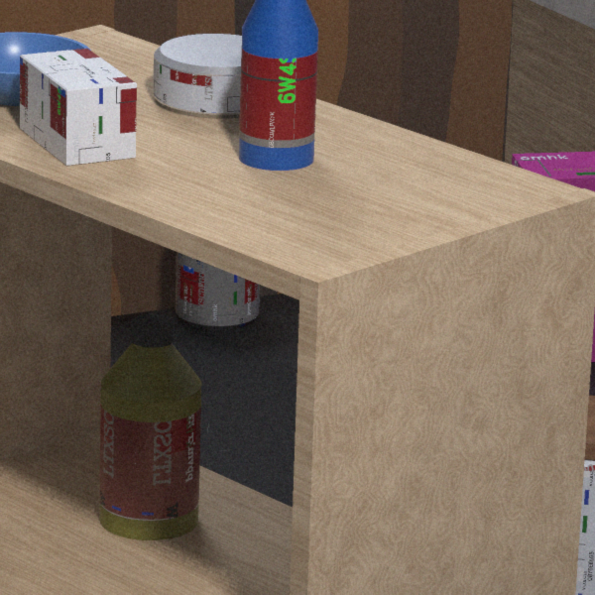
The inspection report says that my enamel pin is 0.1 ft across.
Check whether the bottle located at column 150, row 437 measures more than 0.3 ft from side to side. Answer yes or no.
no
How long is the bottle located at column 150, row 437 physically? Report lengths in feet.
0.5 ft
